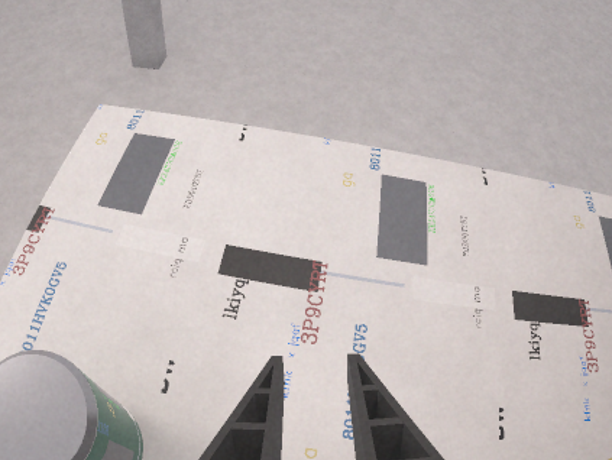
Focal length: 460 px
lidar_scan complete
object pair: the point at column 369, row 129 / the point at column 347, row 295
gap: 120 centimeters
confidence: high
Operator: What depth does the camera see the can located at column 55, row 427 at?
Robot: 16.9 centimeters
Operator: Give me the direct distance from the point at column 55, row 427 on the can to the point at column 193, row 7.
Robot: 196.9 centimeters
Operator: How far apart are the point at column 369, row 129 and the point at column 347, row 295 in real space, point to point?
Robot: 120 centimeters
